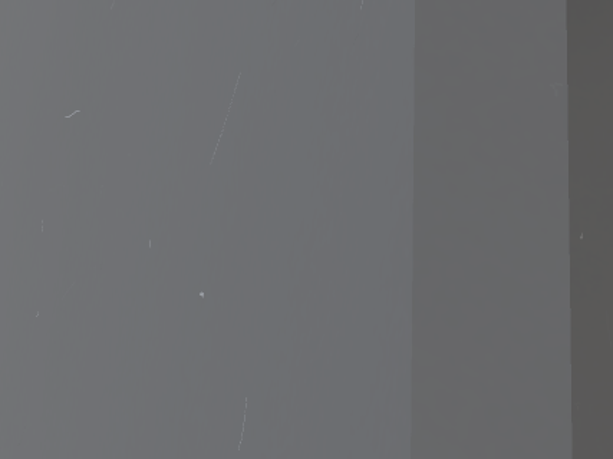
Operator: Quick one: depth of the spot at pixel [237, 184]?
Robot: ~20.1 cm
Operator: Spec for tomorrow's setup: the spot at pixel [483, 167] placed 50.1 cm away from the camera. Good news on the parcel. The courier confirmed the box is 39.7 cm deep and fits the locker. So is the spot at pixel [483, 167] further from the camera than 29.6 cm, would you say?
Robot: no
